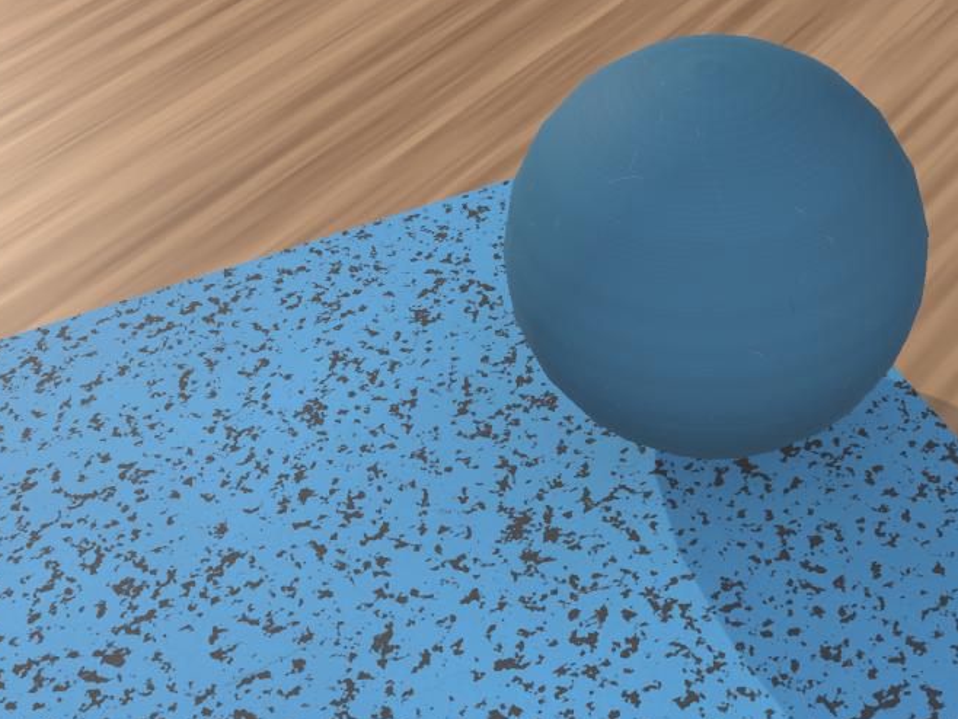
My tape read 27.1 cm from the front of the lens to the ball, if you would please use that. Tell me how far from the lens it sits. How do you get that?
Distance = 27.1 cm, as given
Answer: 27.1 cm
